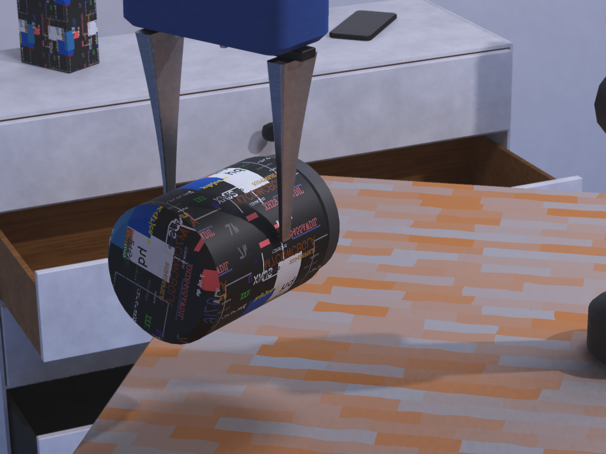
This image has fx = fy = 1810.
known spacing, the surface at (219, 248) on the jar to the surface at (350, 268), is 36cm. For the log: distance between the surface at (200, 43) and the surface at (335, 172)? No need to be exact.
28cm
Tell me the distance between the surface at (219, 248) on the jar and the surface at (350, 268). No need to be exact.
36cm
